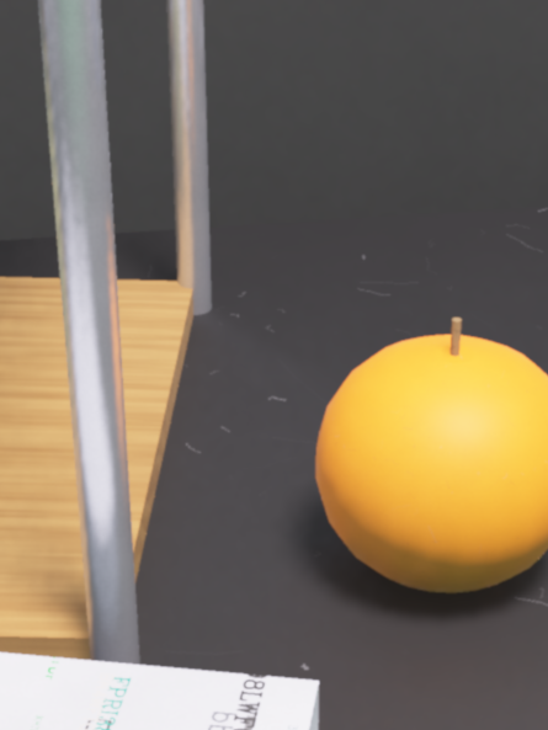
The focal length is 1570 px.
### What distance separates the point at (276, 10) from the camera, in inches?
34.5 inches

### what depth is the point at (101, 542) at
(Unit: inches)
15 inches

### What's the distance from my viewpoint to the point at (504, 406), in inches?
15.9 inches

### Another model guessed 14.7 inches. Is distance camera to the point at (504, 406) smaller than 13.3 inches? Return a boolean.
False

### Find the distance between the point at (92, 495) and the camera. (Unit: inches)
14.7 inches

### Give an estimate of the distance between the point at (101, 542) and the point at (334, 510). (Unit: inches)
2.8 inches

